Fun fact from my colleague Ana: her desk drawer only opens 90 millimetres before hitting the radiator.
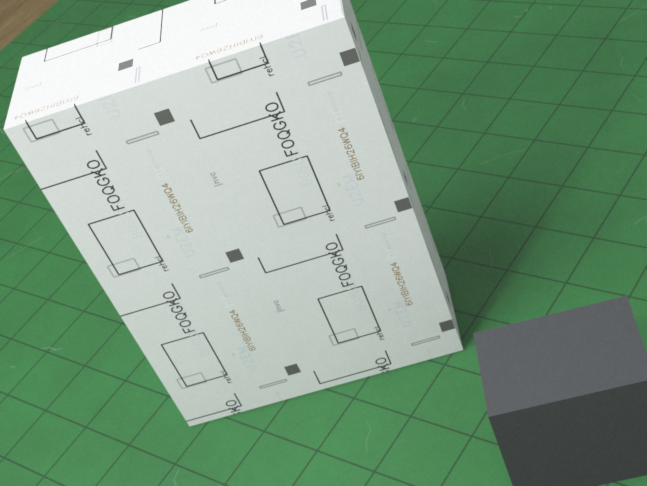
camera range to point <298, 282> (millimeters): 554
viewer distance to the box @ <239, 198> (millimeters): 519
